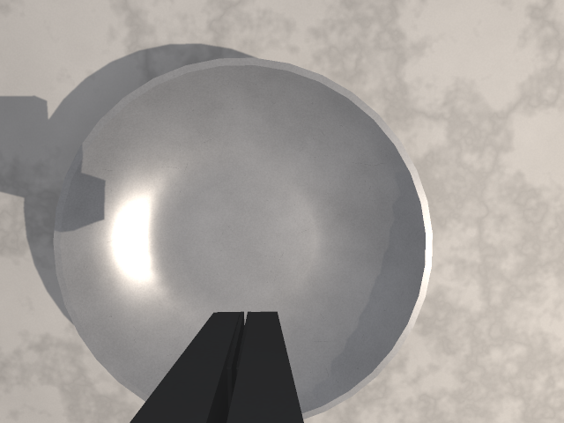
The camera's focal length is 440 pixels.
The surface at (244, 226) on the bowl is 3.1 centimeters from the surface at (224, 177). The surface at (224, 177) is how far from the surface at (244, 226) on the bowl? 3.1 centimeters
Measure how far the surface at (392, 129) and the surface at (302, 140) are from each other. 5.5 centimeters
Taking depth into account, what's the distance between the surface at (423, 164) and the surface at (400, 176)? 4.1 centimeters
